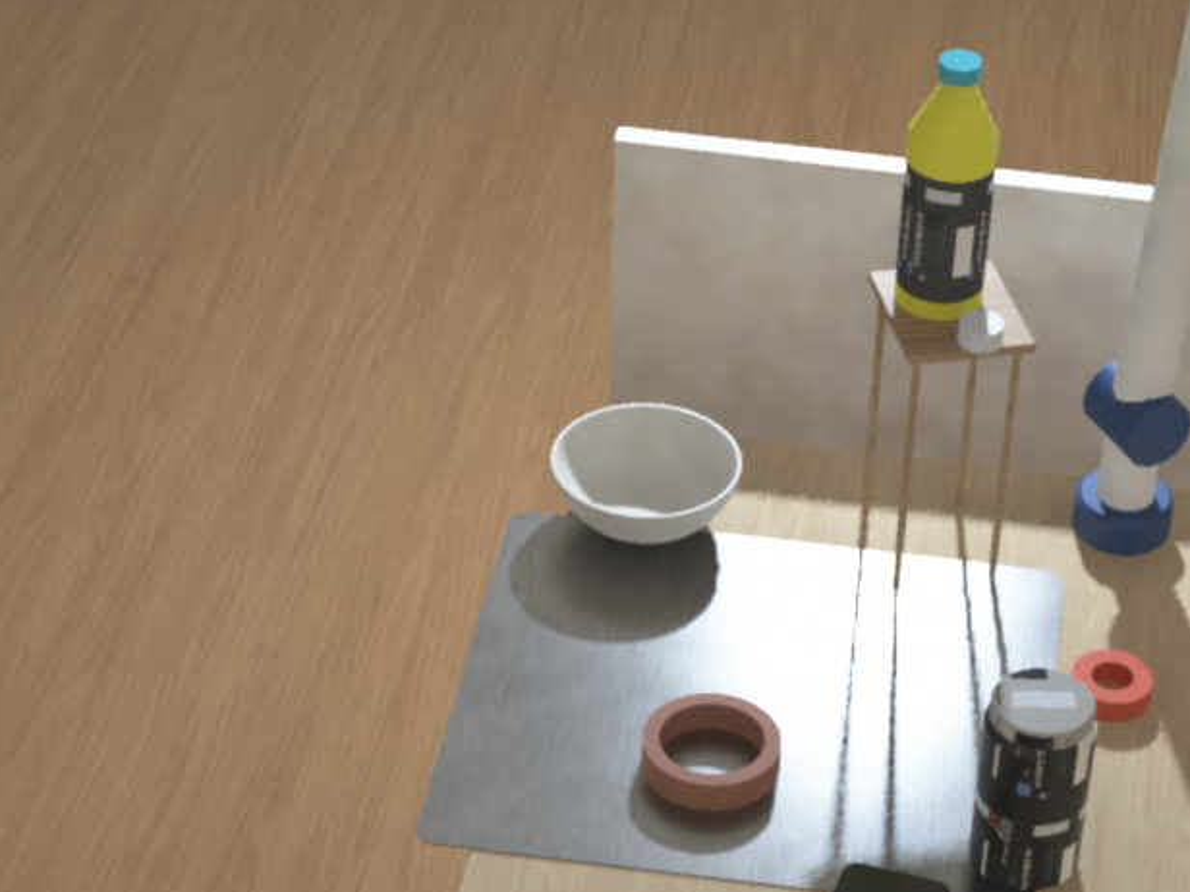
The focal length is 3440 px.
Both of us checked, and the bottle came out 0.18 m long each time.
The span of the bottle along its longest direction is 0.18 m.
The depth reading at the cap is 2.18 m.
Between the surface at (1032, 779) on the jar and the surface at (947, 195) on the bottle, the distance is 0.38 m.
